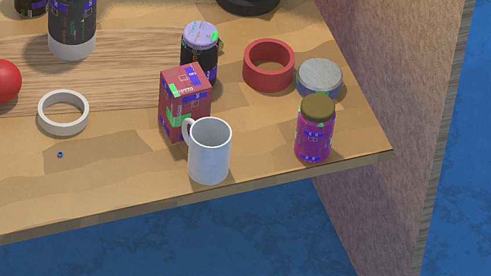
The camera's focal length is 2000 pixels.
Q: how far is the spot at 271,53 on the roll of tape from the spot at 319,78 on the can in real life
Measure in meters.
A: 0.11
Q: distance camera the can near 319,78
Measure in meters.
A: 3.64
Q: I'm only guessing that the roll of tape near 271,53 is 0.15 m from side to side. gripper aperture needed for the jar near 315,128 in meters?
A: 0.06
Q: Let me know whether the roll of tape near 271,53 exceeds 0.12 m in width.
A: nope
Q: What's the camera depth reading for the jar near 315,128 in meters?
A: 3.47
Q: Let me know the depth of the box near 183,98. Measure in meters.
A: 3.48
